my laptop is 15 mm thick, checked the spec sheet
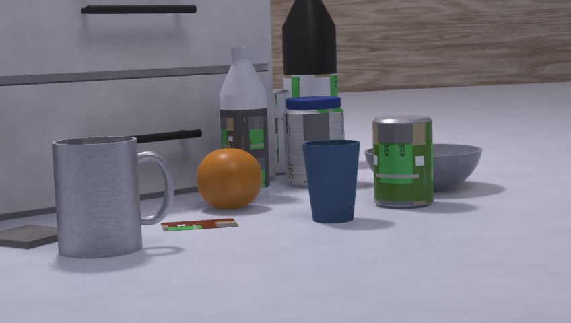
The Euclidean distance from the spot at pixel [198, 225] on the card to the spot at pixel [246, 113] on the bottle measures 213 mm.
